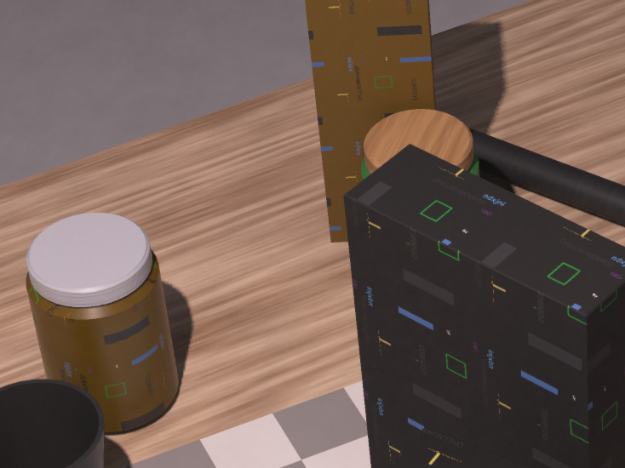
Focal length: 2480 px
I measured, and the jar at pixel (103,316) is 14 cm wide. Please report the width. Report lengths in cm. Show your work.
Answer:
Actual span = 14.0 cm (as stated)
There's nothing to calculate: the width is 14.0 cm.
